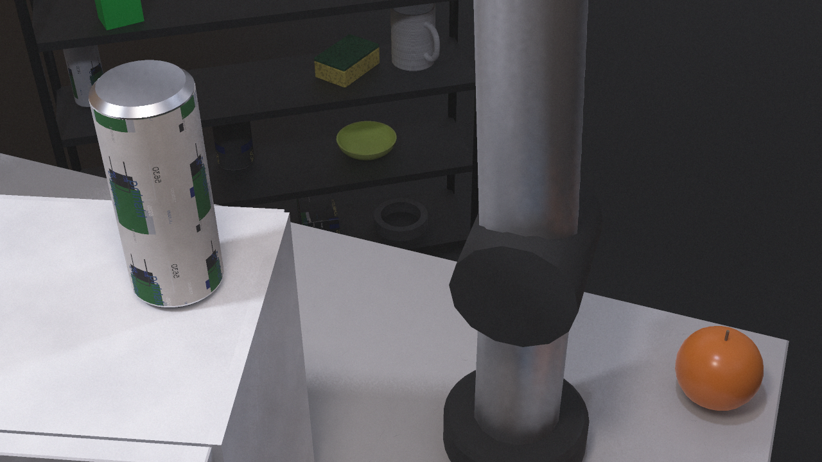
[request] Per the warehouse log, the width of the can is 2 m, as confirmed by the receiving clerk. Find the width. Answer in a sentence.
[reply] About 2 inches, going by the photo. Is 2 m a typo?
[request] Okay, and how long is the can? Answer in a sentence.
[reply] My estimate is 5.5 inches.
